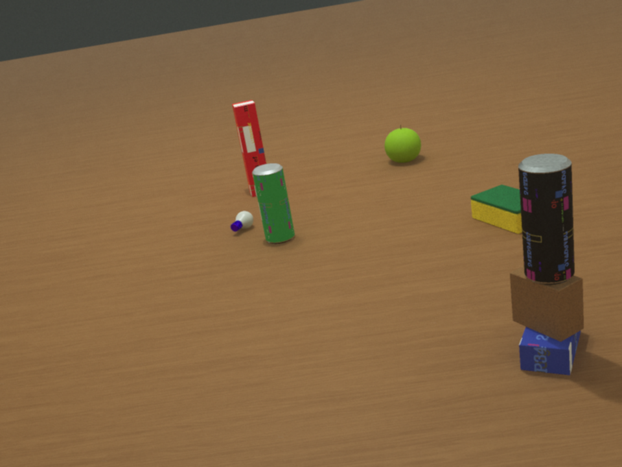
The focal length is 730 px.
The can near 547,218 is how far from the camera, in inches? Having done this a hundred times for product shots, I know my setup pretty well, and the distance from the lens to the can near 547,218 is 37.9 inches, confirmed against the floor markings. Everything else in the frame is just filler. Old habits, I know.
37.9 inches
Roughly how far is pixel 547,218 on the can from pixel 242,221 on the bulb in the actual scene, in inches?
35.4 inches
